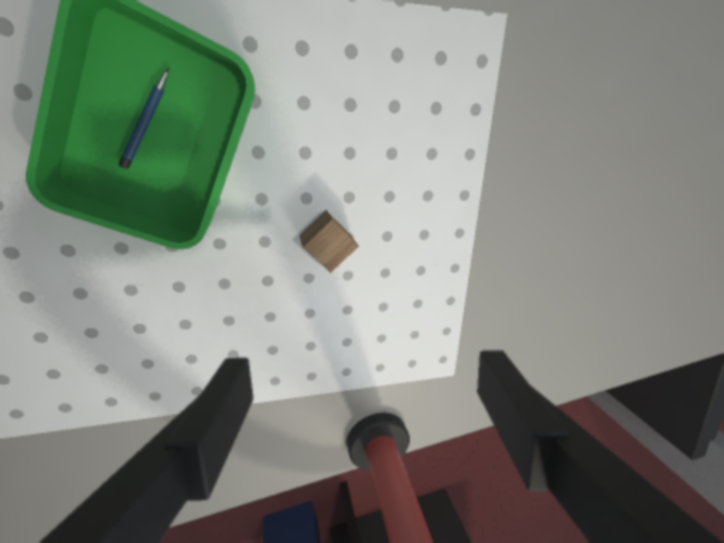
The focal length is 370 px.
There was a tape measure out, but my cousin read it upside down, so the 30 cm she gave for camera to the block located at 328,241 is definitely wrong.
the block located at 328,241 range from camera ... 36.7 cm.
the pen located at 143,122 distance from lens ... 31.9 cm.
